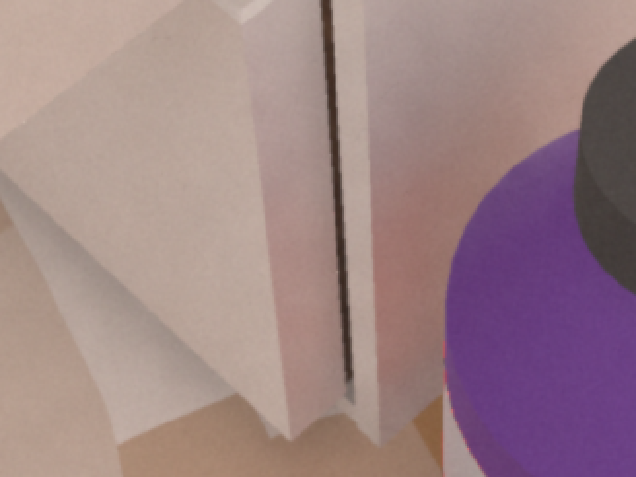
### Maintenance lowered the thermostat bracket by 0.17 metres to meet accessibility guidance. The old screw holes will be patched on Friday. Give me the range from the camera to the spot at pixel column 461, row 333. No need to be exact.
about 0.25 metres

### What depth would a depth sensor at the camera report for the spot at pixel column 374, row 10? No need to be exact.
about 0.24 metres

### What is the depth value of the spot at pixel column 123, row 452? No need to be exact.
about 0.34 metres

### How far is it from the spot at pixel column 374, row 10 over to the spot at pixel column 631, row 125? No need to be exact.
about 0.04 metres

